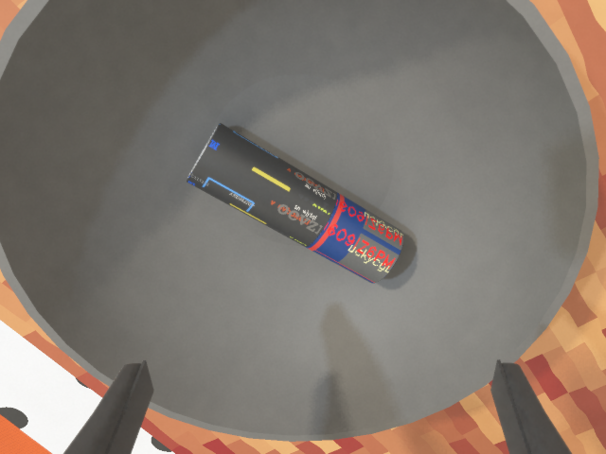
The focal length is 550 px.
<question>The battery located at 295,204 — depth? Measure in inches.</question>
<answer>6.6 inches</answer>
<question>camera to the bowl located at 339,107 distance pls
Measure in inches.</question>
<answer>6.8 inches</answer>
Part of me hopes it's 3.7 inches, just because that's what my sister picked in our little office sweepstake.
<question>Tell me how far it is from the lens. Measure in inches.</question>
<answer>6.8 inches</answer>
